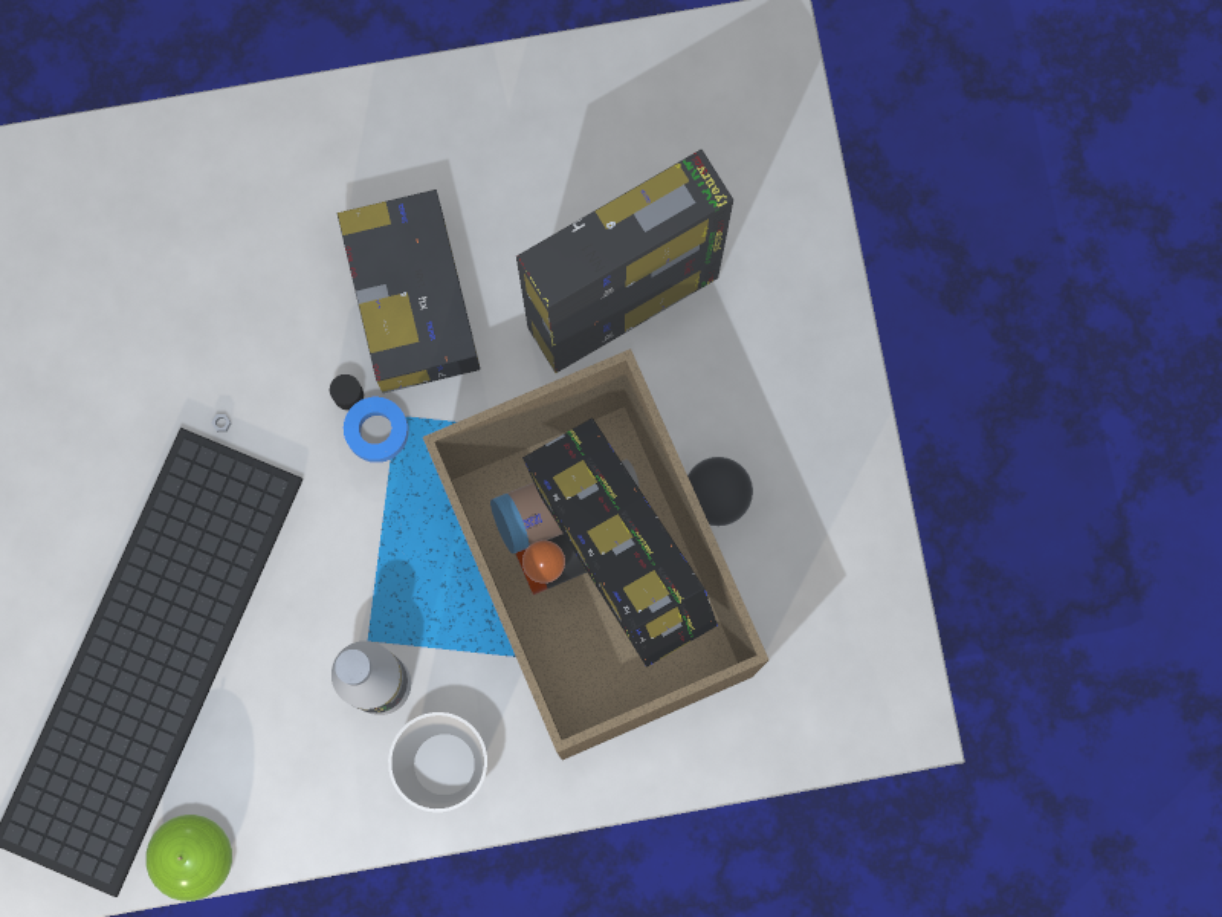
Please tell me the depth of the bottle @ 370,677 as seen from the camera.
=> 1.9 m
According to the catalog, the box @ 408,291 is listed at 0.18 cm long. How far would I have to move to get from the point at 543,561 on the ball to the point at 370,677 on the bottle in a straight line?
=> 0.21 m
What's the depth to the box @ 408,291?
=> 2.1 m
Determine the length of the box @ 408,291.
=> Roughly 0.18 m. The 0.18 cm figure must have the wrong number or unit.
